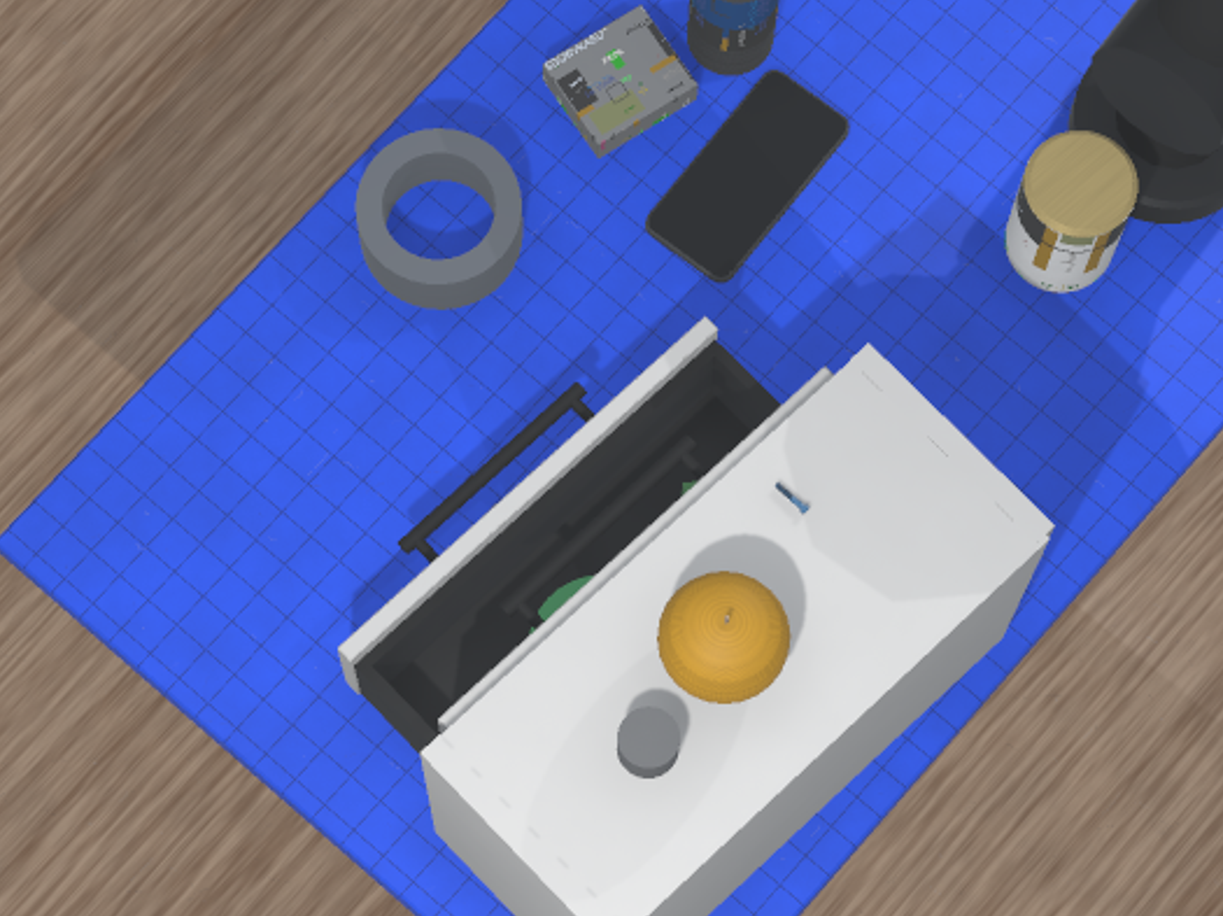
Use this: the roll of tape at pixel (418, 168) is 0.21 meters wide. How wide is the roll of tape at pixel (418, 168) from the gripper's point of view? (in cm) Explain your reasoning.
True span = 21.0 cm (given)
So the width is 21.0 cm.
